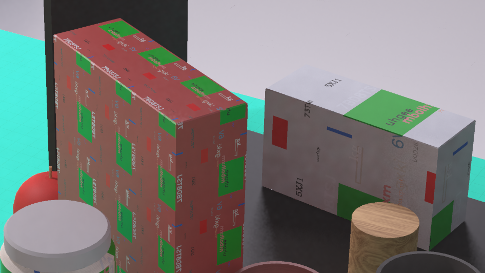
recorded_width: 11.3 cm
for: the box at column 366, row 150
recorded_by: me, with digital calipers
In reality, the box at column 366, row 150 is 11.3 cm wide.
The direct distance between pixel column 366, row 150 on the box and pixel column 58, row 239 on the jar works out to 32.3 cm.
